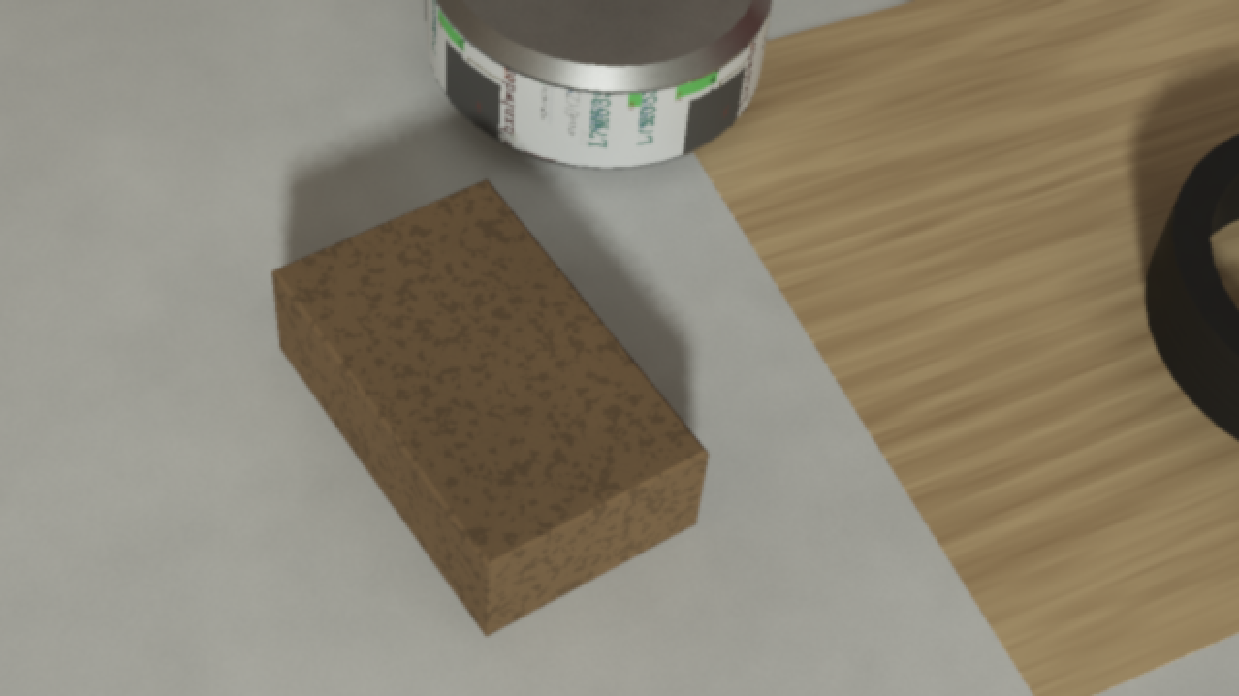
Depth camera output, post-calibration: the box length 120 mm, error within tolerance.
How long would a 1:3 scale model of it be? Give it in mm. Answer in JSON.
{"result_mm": 40}
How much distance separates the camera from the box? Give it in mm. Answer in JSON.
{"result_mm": 561}
